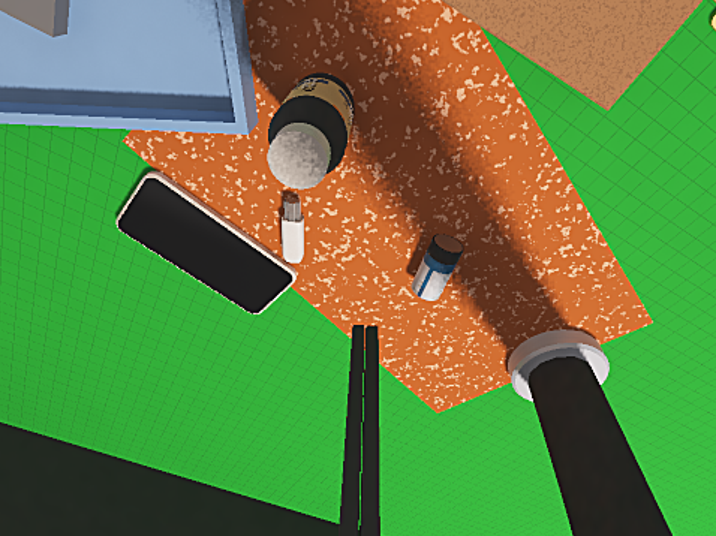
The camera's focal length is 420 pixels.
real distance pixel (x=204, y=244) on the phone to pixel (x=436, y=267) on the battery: 19 cm
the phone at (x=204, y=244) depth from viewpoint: 35.1 cm
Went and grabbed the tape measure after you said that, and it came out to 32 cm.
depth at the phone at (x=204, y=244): 32 cm
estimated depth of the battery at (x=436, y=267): 29.9 cm
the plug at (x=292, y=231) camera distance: 30.2 cm
